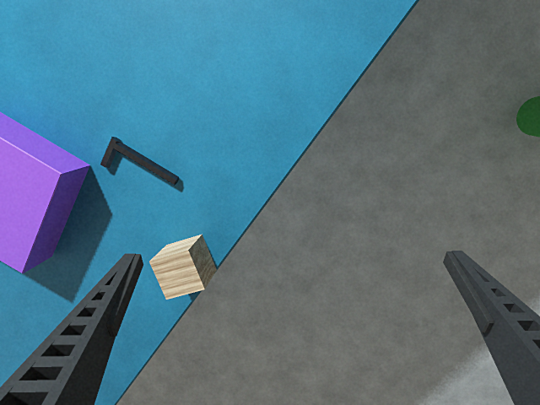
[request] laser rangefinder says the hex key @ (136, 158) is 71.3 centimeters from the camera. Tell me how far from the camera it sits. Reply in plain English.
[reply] The hex key @ (136, 158) is at a depth of 71.3 centimeters.
